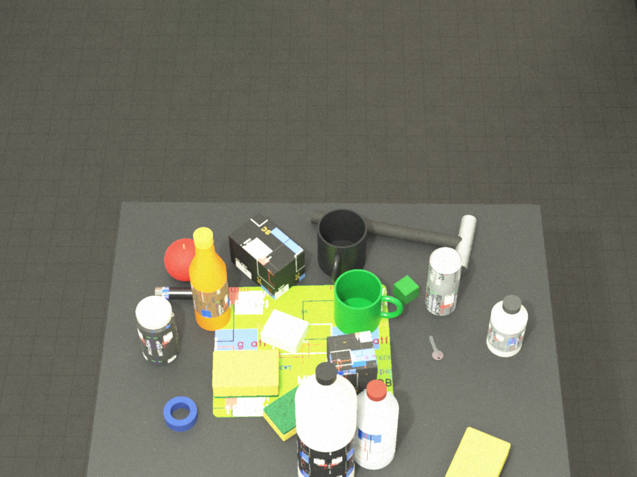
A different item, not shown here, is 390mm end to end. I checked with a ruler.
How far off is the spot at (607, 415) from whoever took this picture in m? Around 3.04m
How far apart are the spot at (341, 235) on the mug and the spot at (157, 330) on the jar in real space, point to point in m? Around 0.4m
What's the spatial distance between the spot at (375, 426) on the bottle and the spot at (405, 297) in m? Around 0.33m
